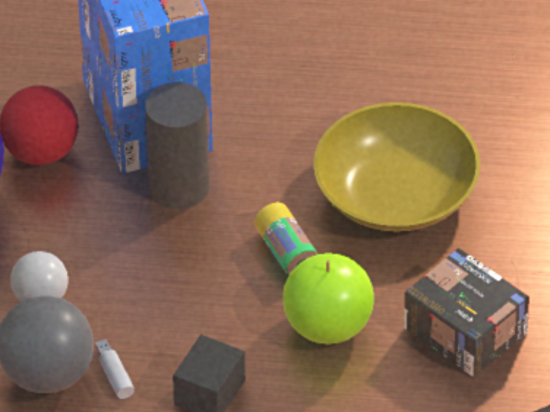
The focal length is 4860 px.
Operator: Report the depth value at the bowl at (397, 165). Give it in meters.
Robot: About 3.5 metres
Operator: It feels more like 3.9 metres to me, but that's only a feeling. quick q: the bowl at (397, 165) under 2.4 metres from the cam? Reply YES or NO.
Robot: NO
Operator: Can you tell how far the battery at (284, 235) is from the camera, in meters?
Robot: About 3.4 metres
